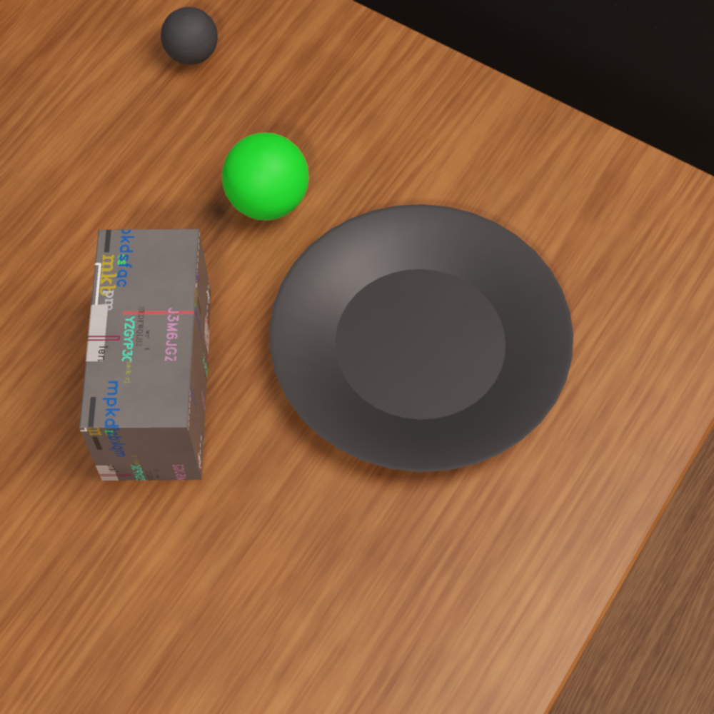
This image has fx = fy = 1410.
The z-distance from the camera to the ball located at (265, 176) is 89.2 centimeters.
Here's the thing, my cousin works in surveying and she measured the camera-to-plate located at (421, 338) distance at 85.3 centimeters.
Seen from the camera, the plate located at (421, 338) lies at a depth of 85.3 centimeters.
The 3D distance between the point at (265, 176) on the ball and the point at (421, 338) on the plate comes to 13.6 centimeters.
